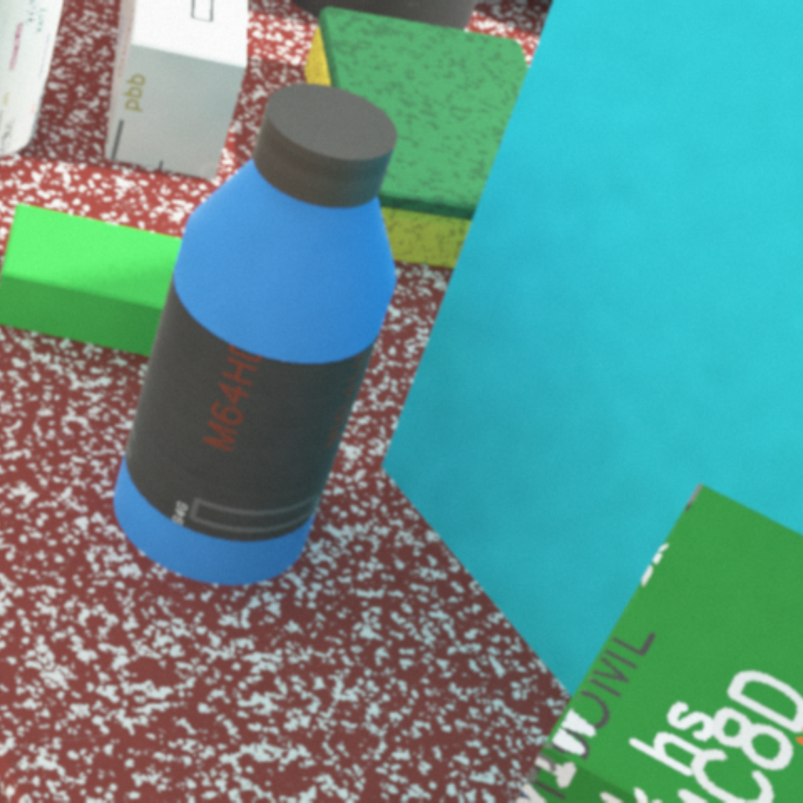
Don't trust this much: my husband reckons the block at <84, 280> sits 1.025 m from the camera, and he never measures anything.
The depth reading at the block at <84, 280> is 0.583 m.
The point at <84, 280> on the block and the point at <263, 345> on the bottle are 0.112 m apart.
